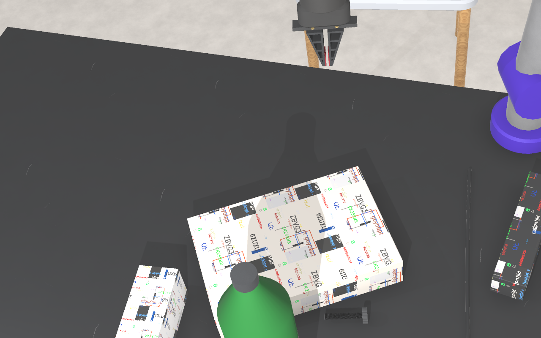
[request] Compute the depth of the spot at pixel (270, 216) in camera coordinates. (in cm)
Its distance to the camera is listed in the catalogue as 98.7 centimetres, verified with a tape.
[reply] 98.7 centimetres
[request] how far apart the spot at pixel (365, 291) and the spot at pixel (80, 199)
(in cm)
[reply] 41.4 centimetres
